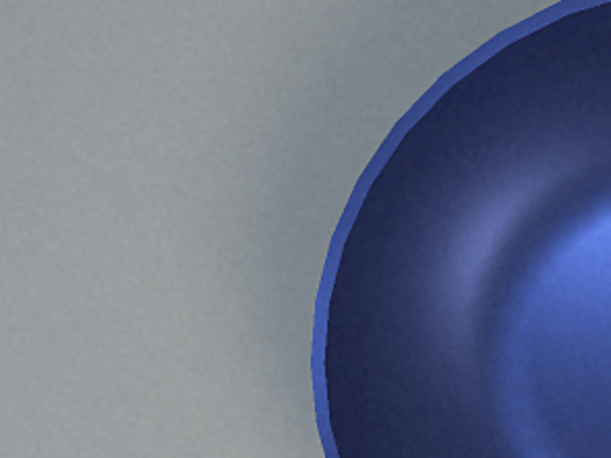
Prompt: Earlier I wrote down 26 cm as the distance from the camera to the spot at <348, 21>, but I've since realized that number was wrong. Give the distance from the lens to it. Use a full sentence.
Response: The distance from the camera to the spot at <348, 21> is 24 cm.

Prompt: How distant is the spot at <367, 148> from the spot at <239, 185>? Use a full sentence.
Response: Measured in 3D, the distance from the spot at <239, 185> to the spot at <367, 148> is 3.2 cm.

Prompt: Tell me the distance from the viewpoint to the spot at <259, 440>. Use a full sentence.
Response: The distance between the lens and the spot at <259, 440> is 25.4 cm.

